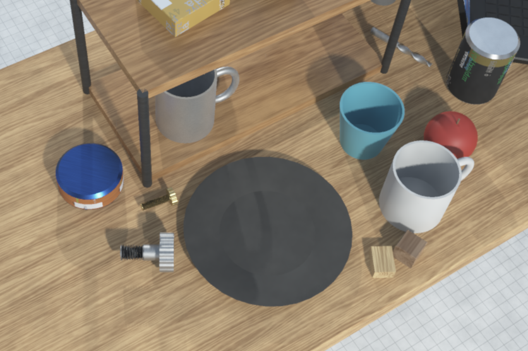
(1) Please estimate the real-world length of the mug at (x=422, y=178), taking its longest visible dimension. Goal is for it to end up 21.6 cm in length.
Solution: 11.8 cm
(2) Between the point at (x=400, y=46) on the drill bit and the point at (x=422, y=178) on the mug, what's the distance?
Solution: 22.8 cm
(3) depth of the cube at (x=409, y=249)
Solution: 108.7 cm
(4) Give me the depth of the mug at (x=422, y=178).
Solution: 117.1 cm
